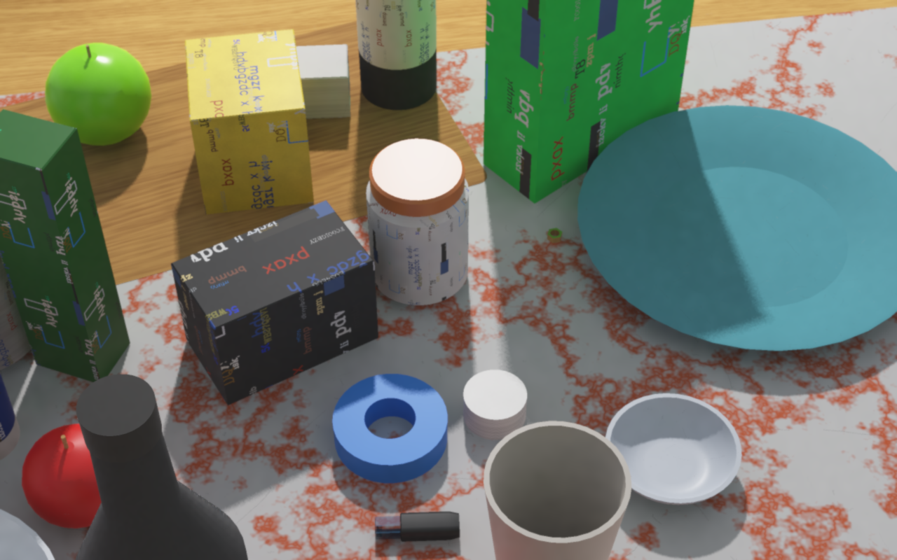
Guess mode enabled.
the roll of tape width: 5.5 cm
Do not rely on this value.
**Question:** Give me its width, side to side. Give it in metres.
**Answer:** 0.07

